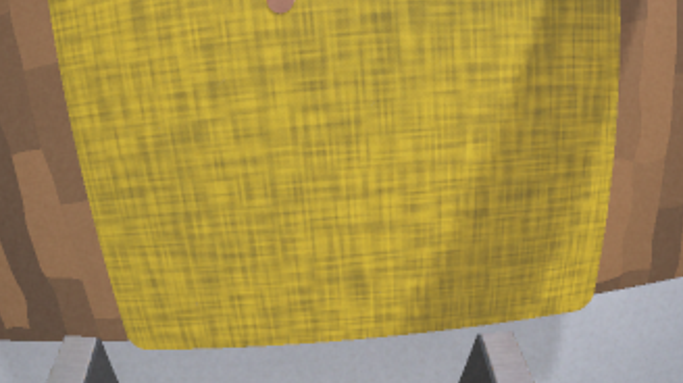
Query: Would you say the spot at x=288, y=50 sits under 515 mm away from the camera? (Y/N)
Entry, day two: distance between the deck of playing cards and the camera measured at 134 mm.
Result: Y
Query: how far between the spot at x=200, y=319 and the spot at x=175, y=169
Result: My estimate is 137 mm.
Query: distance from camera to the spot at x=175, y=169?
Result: That's 386 mm.
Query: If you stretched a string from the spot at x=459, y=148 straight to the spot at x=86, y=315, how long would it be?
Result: That's roughly 351 mm.
